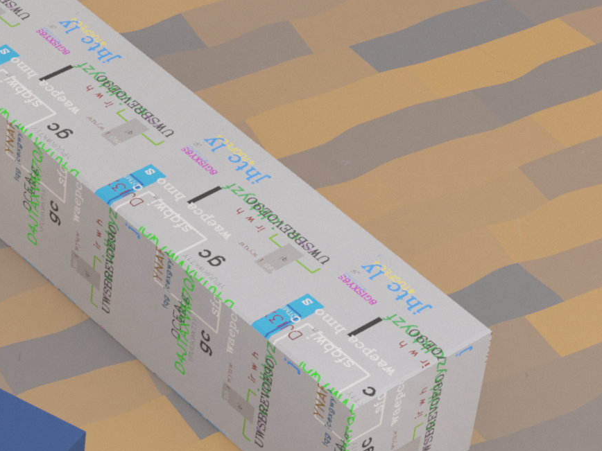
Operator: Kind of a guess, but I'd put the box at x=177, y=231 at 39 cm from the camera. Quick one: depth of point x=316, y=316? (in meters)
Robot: 0.707 m.
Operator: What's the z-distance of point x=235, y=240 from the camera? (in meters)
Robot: 0.724 m.
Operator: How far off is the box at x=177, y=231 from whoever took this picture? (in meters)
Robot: 0.724 m.
